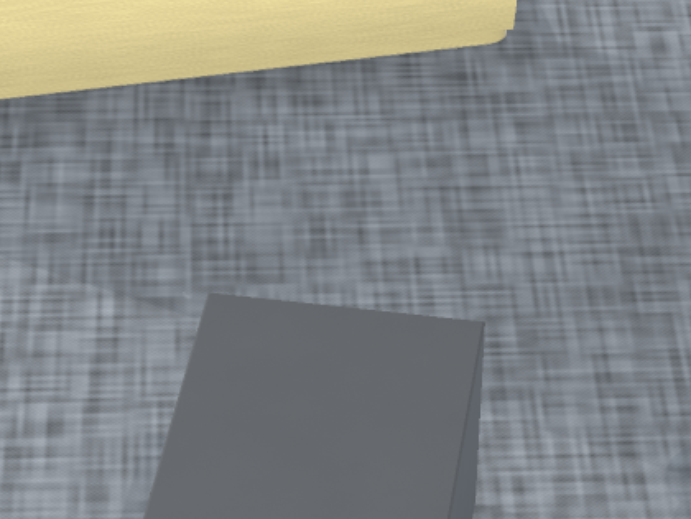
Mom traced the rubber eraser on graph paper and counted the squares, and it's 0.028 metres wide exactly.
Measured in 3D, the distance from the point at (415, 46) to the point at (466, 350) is 0.278 metres.
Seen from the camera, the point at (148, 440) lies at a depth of 1.091 metres.
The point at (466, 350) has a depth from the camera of 1.008 metres.
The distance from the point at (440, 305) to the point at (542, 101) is 0.13 metres.
